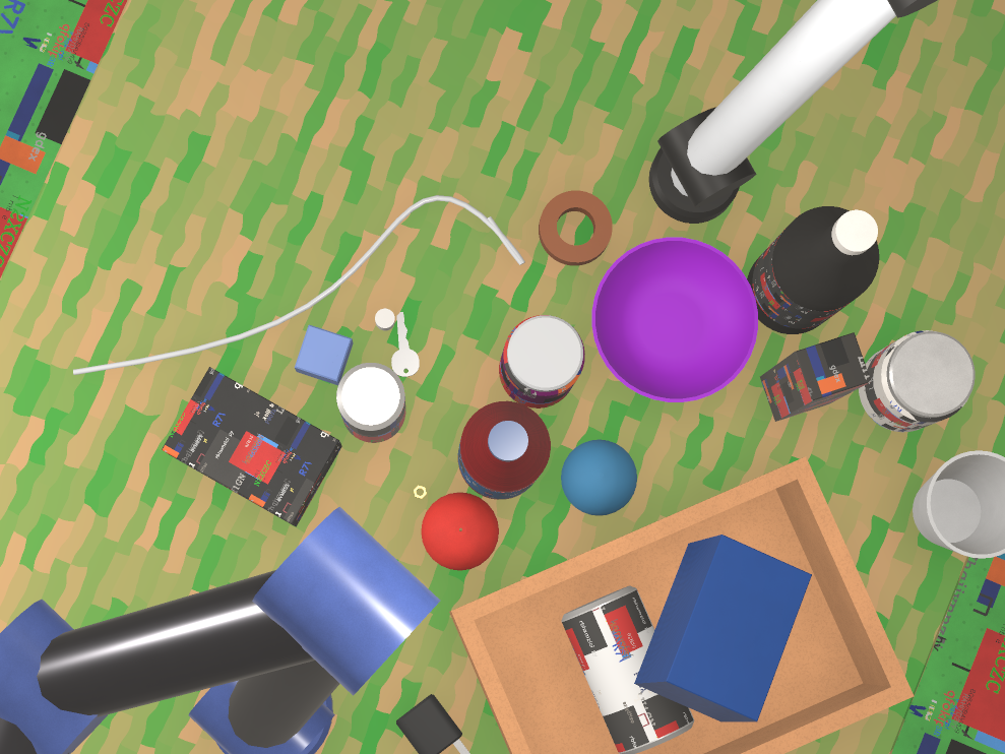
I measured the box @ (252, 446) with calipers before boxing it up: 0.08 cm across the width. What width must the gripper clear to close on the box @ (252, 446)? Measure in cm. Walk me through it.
0.08 cm can't be right, so I'll go by the picture.
Depth ≈ 190.9 cm
Edges: (229, 487), (276, 404)
Size in the image = √((276 − 229)² + (487 − 404)²) = 95 px
Focal length ≈ 2390 px
True size = depth × size in the image ÷ focal length = 190.9 × 95 ÷ 2390 = 7.6 cm
